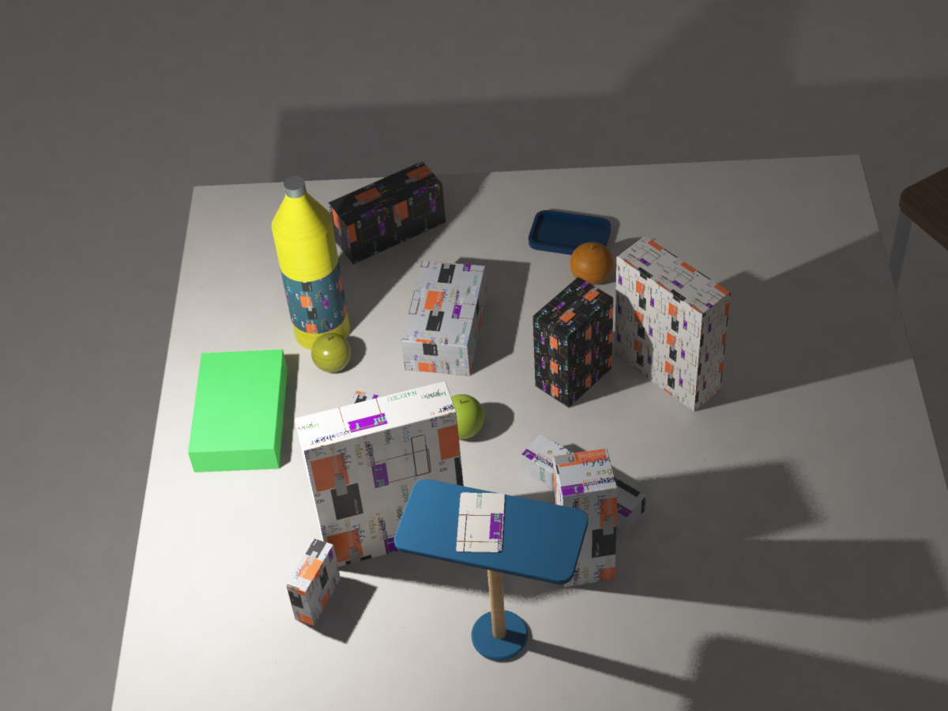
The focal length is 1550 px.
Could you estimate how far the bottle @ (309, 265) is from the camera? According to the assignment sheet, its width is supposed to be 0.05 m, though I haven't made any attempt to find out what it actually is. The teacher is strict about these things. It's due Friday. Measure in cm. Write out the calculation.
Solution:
Actual span ≈ 8.7 cm
Opposite edges: (279, 267), (337, 255)
Span in the image = √((337 - 279)² + (267 - 255)²) = 59 px
Depth = focal length × actual span / span in the image = 1550 × 8.7 / 59 = 228.6 cm
